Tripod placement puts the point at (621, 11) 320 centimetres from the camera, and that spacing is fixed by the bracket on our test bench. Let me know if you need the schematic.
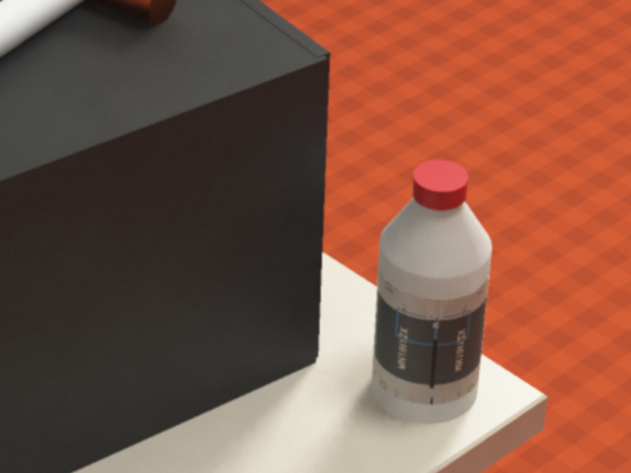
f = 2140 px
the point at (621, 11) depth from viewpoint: 320 centimetres.
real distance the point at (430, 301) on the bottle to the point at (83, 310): 19.7 centimetres.
